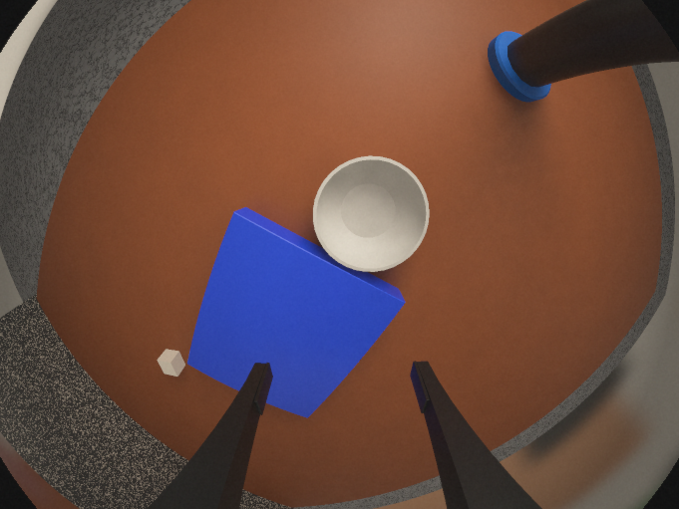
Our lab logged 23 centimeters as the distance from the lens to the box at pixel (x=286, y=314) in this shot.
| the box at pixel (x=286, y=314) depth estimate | 23 centimeters. |
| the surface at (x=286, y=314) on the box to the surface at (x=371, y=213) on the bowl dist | 12.6 centimeters. |
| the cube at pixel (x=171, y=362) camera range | 26.7 centimeters. |
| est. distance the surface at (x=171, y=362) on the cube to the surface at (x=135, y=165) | 26.4 centimeters. |
